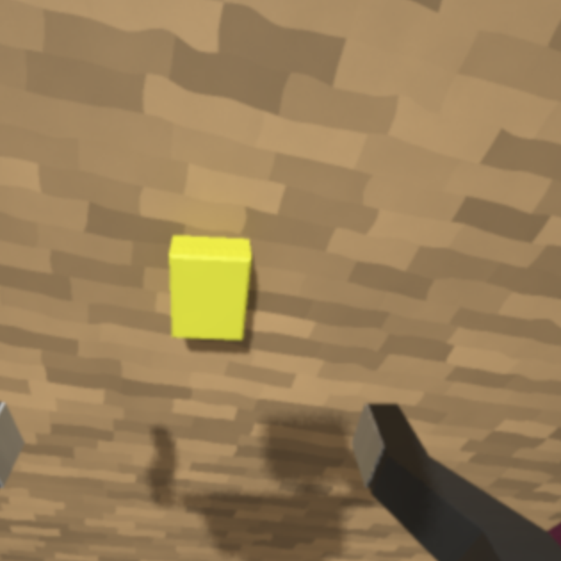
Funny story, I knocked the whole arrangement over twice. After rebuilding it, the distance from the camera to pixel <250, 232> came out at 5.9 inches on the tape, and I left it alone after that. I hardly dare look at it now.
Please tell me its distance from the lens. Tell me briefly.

From what you told me, 5.9 inches.

